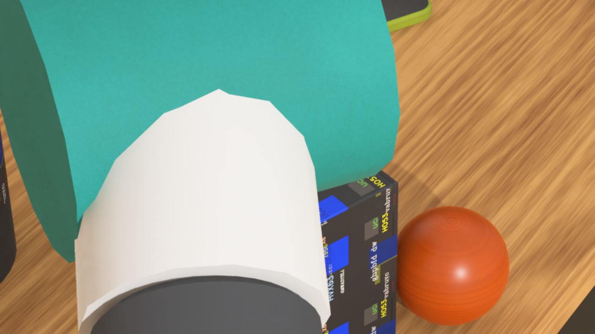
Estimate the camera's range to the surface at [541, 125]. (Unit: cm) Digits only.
109.6
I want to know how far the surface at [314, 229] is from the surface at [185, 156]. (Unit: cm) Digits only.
3.6
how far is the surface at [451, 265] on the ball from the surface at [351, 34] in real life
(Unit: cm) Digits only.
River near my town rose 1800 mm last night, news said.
46.7
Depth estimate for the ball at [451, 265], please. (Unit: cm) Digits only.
94
